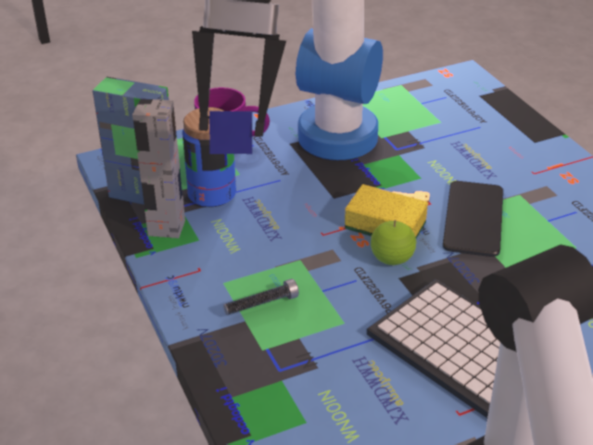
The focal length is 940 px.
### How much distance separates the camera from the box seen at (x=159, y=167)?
approx. 1226 mm

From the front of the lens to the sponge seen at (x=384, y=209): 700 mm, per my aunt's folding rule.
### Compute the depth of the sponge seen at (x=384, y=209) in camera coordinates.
700 mm

